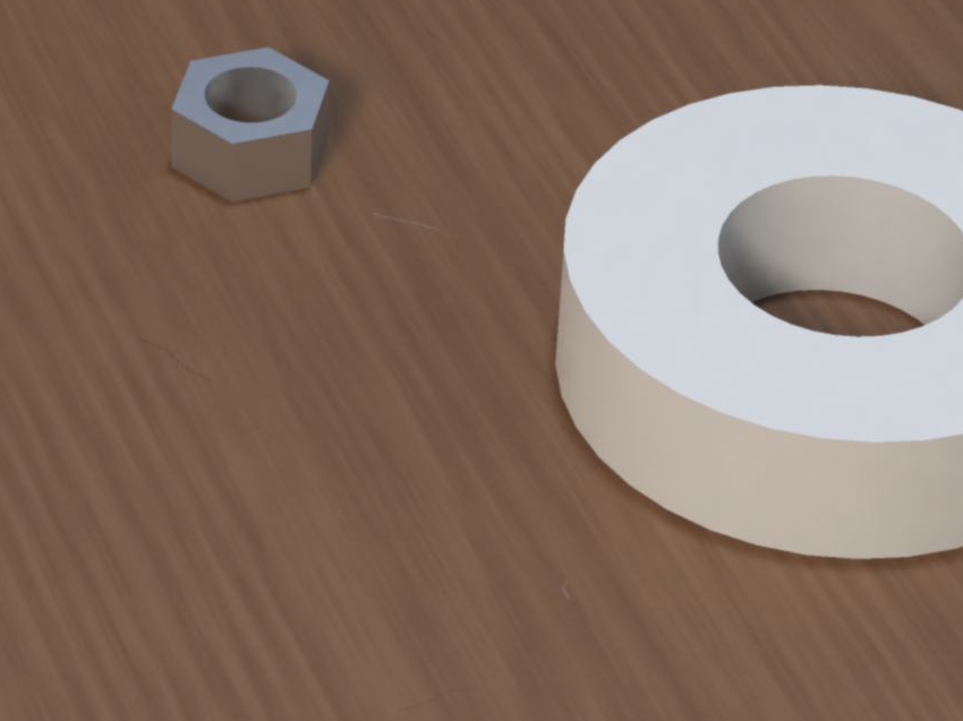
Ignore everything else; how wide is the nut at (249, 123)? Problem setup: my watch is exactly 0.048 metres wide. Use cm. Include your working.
Distance from the camera ≈ 55.3 cm
Endpoints: (172, 125), (326, 125)
Size in pixels = 326 - 172 = 154 px
Focal length ≈ 4120 px
True size = distance from the camera · size in pixels / focal length = 55.3 · 154 / 4120 = 2.1 cm
